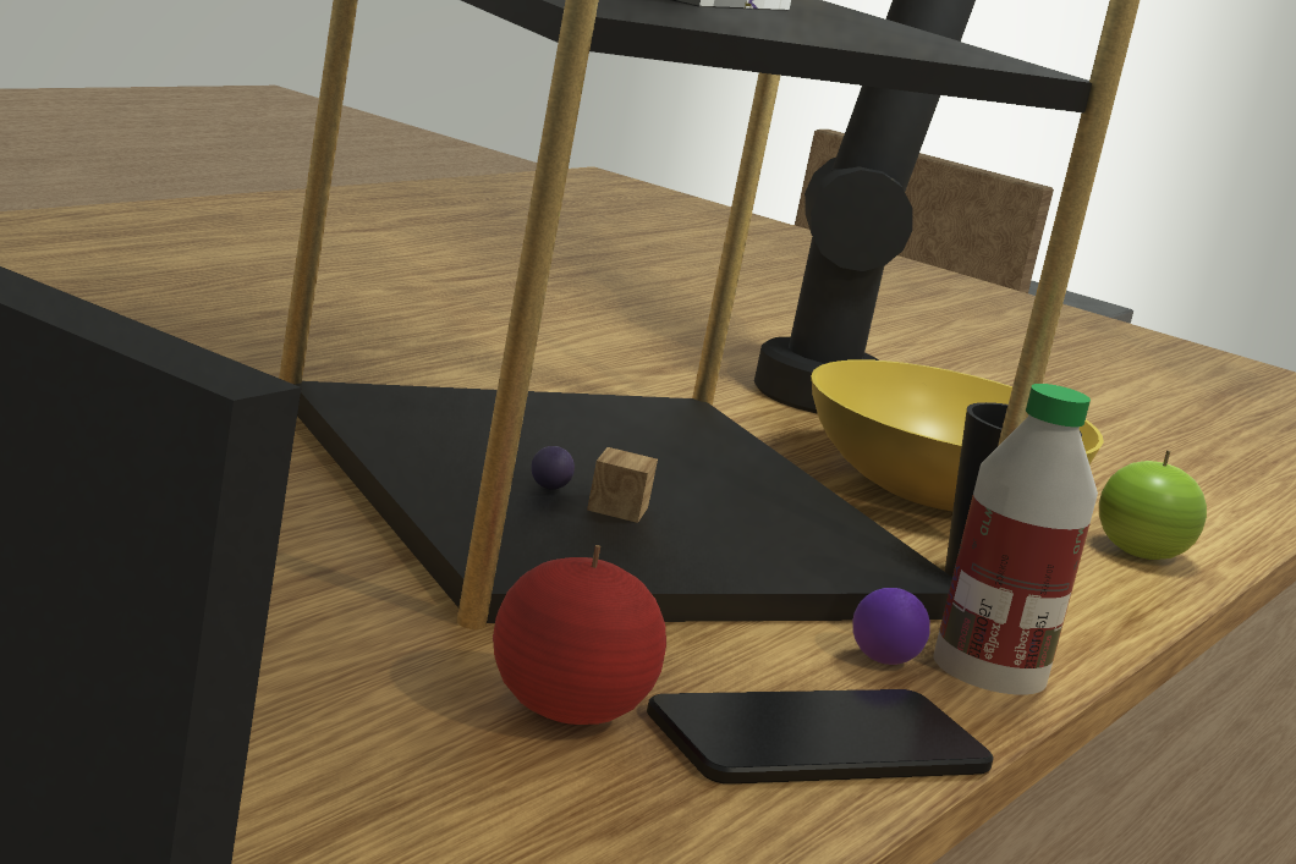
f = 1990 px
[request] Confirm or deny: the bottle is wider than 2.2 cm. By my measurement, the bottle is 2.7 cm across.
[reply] Yes.
